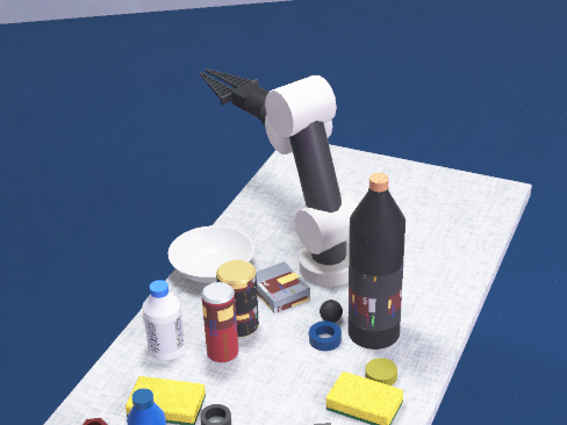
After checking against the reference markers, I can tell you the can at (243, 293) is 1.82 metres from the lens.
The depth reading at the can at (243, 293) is 1.82 metres.
